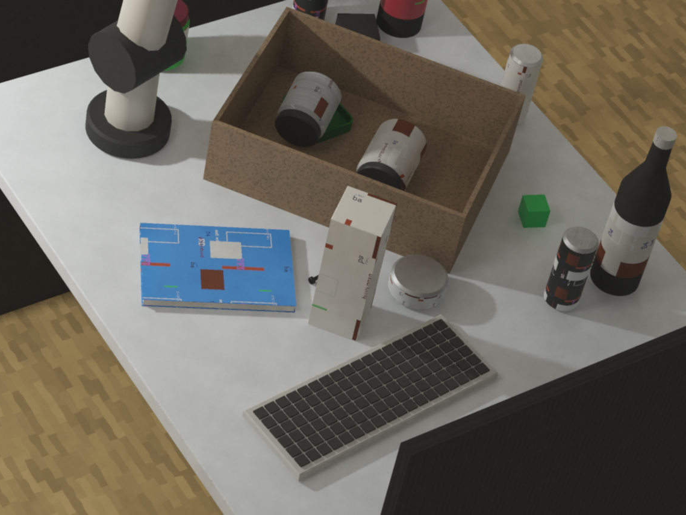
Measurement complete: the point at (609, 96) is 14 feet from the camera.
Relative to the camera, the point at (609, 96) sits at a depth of 14 feet.
